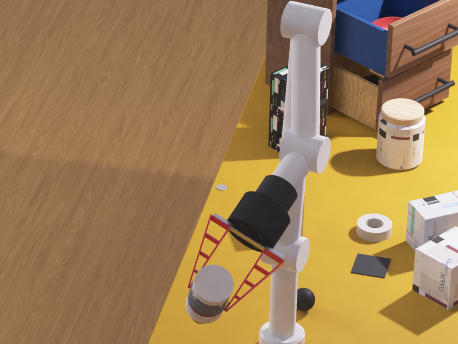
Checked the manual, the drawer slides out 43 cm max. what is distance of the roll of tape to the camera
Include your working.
Real span ≈ 6.2 cm
Endpoints: (357, 227), (391, 227)
Span in pixels = 391 - 357 = 34 px
Focal length ≈ 2030 px
Distance = focal length * real span / span in pixels = 2030 * 6.2 / 34 = 370.2 cm
